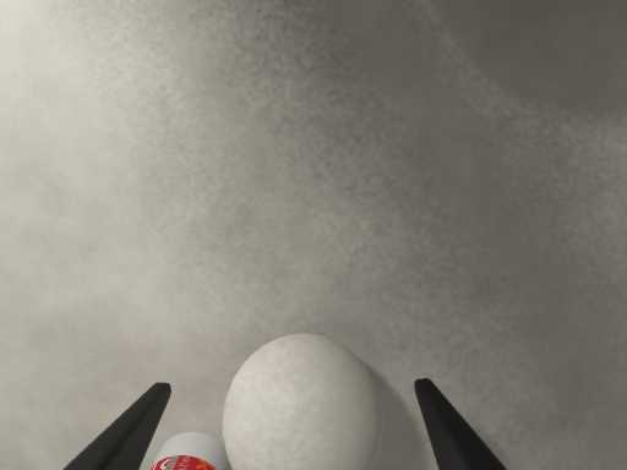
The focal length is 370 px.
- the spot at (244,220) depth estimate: 7 inches
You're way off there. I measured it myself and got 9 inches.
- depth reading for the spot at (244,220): 9 inches
